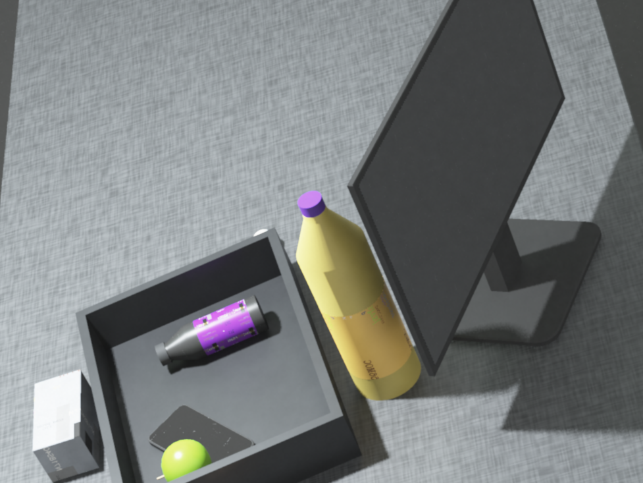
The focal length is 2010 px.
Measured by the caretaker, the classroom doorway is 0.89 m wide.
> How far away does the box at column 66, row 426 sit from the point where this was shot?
About 2.63 m.
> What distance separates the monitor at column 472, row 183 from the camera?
About 2.49 m.
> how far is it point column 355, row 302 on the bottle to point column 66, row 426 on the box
About 0.45 m.
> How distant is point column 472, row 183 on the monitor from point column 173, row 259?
About 0.6 m.
